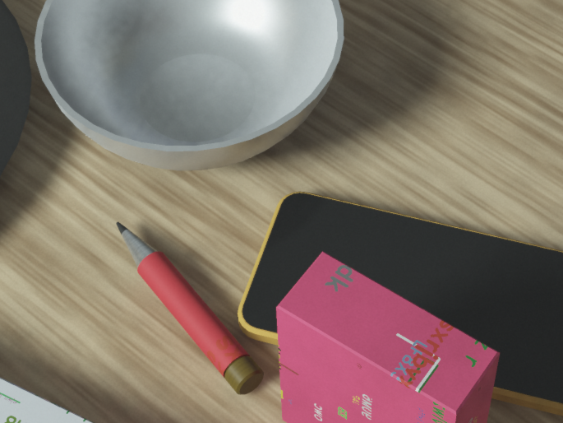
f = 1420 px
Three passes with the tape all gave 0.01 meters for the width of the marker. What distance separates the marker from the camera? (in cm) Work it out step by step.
True size: about 1.0 cm (as stated)
Edge pixels: (173, 316), (198, 295)
Size in the image = sqrt((198 - 173)^2 + (316 - 295)^2) = 33 px
Depth = focal length * true size / size in the image = 1420 * 1.0 / 33 = 43.0 cm
